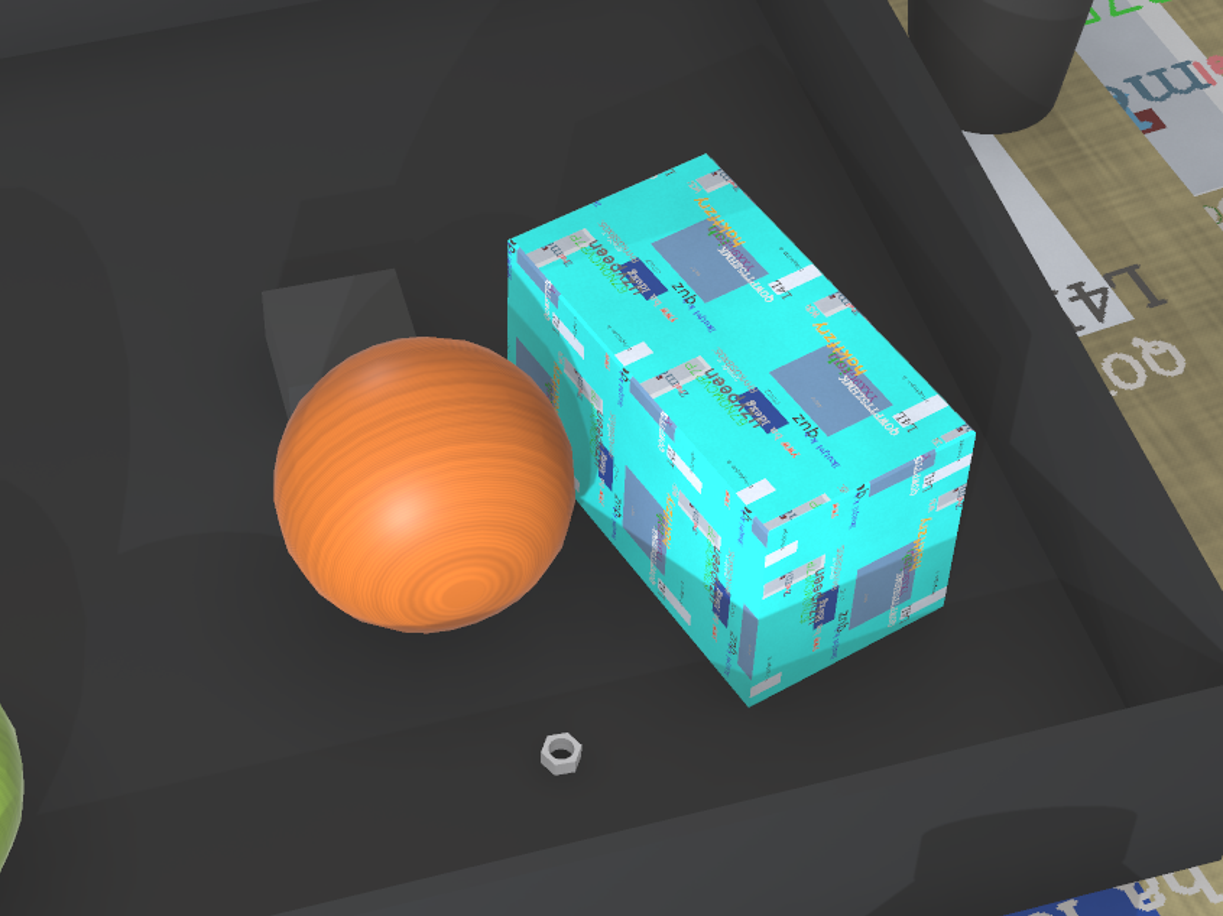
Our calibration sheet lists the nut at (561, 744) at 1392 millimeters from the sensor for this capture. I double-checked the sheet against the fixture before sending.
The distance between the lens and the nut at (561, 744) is 1392 millimeters.
